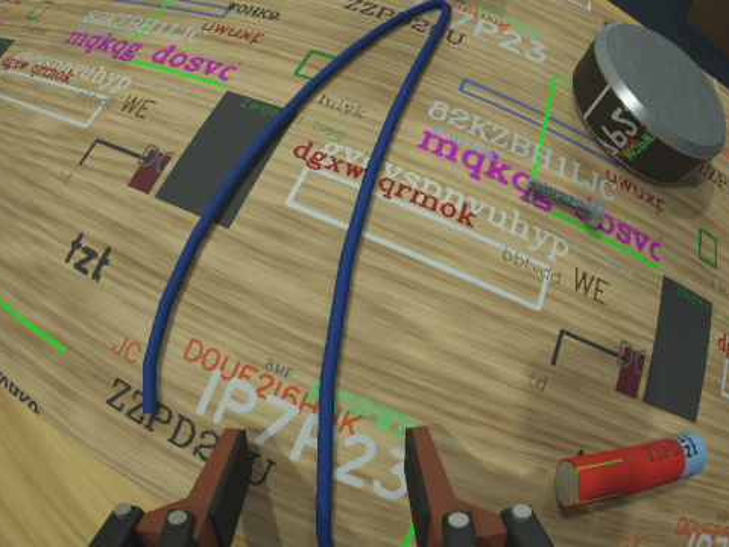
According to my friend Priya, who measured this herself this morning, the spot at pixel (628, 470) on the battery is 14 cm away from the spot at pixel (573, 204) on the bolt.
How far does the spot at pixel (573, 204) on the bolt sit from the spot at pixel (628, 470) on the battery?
It comes to 14 cm.

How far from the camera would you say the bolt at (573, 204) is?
21.5 cm.

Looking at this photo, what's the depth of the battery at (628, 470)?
15.9 cm.

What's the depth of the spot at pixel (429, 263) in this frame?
Depth: 20.8 cm.

